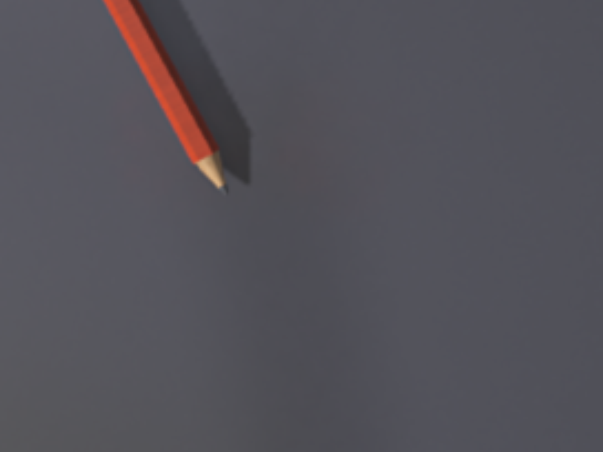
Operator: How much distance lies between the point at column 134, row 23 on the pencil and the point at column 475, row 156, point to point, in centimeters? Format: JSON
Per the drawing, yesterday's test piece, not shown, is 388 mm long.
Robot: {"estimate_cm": 13}
